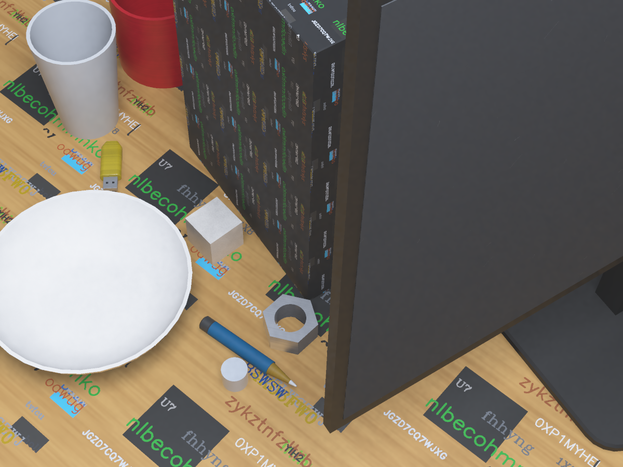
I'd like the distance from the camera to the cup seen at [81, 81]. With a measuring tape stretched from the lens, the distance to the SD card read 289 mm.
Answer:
Approximately 945 mm
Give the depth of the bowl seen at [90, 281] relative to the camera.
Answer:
Approximately 939 mm
